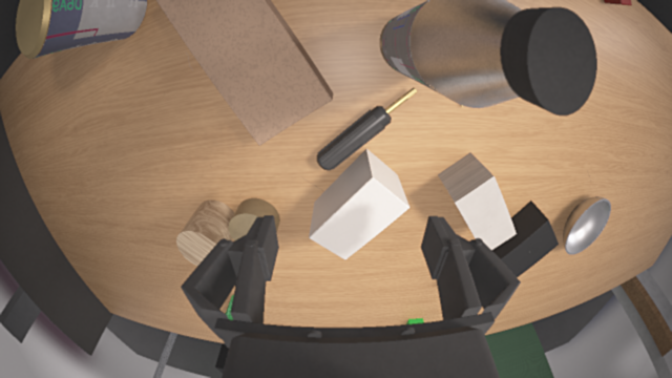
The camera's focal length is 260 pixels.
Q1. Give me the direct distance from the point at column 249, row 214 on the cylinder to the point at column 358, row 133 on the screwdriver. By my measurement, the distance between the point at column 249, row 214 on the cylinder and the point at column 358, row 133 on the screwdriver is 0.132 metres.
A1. 0.132 metres.

